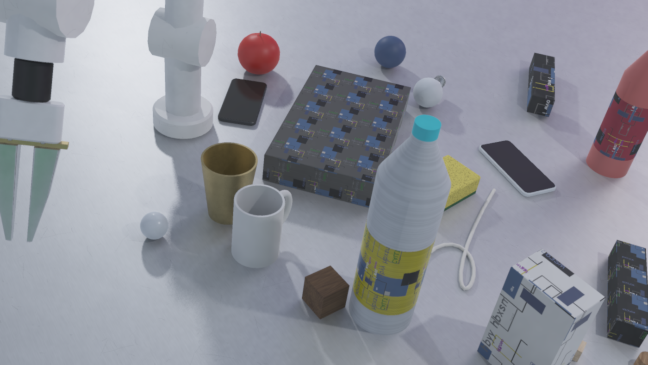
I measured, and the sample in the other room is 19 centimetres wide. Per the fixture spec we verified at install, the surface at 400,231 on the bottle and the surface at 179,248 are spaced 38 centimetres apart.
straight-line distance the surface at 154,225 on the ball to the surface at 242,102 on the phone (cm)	41.8
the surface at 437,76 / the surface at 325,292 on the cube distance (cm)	69.1
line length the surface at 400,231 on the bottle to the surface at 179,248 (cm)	38
